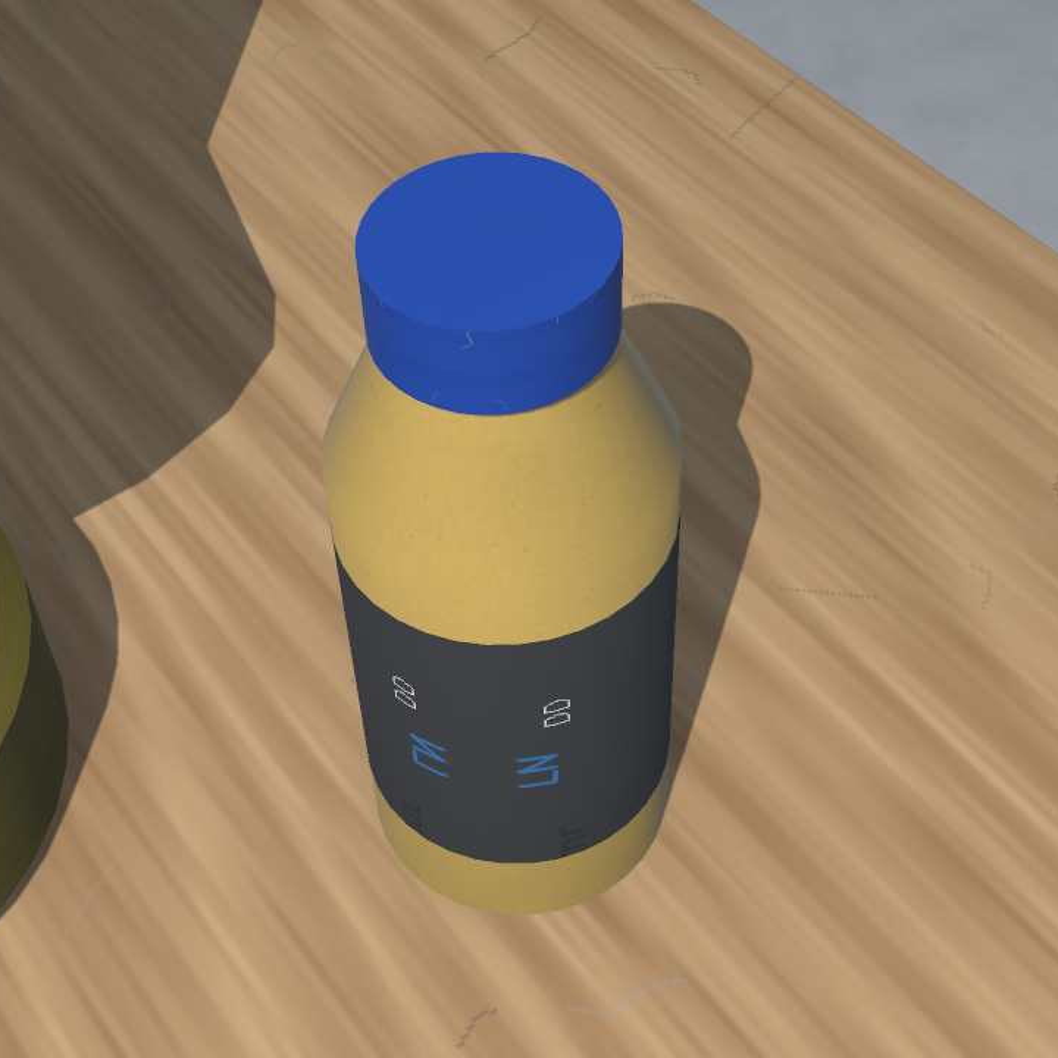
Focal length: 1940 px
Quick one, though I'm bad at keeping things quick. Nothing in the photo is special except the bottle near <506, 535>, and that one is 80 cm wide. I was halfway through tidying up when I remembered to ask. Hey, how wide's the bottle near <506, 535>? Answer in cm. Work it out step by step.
80 cm can't be right, so I'll go by the picture.
Distance: about 24.0 cm
Edges: (335, 559), (679, 507)
Span in the image = sqrt((679 - 335)^2 + (559 - 507)^2) = 348 px
Actual span = distance * span in the image / focal length = 24.0 * 348 / 1940 = 4.3 cm
